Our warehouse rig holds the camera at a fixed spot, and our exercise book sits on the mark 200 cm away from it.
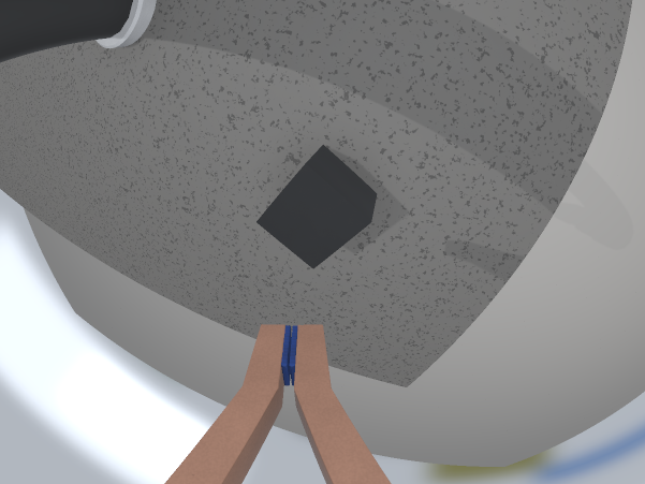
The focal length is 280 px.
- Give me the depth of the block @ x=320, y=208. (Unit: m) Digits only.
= 0.191
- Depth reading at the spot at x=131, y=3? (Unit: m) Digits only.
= 0.142
